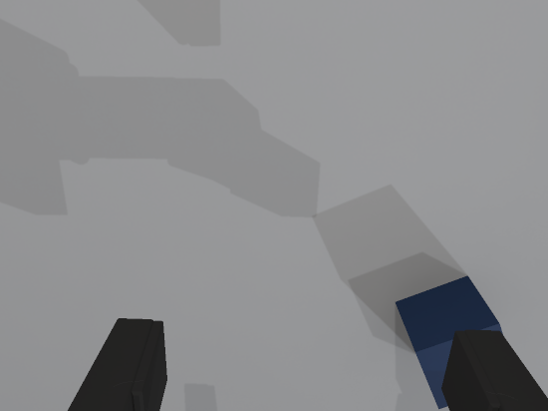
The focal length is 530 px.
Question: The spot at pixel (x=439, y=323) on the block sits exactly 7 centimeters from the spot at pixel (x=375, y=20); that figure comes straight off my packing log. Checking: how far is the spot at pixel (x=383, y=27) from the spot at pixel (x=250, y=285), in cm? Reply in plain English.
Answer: 6.8 centimeters

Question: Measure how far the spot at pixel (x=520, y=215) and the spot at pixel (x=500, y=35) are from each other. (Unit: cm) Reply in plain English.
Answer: I get 4.4 centimeters.

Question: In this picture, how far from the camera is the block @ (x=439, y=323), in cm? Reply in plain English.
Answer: Depth: 12.5 centimeters.

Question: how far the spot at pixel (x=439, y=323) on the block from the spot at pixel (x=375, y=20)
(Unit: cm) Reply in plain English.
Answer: You said it's 7 centimeters.

